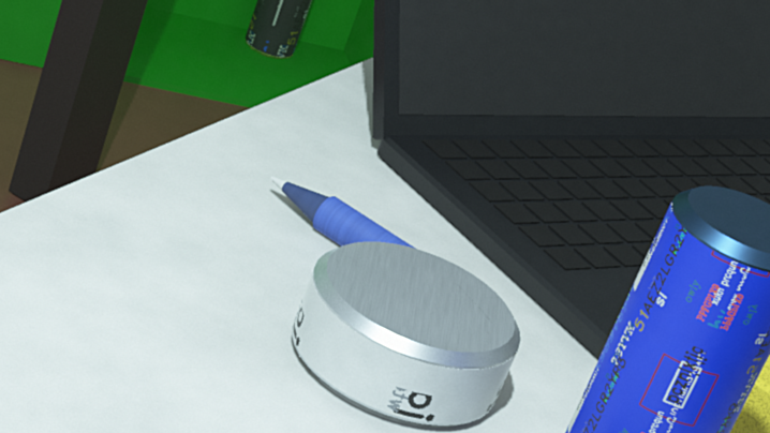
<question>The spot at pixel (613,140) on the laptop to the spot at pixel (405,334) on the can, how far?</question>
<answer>334 mm</answer>
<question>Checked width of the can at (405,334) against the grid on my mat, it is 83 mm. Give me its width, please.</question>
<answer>83 mm</answer>
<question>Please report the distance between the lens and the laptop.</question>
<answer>1092 mm</answer>
